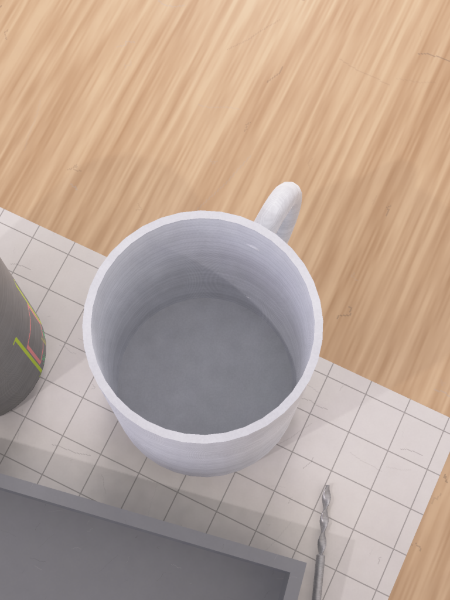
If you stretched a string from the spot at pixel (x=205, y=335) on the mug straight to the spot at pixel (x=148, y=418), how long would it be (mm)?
46
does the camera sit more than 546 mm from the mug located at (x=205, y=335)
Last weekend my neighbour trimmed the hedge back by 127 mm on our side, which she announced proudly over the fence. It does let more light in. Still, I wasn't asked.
No
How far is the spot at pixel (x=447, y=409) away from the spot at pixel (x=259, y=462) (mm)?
90
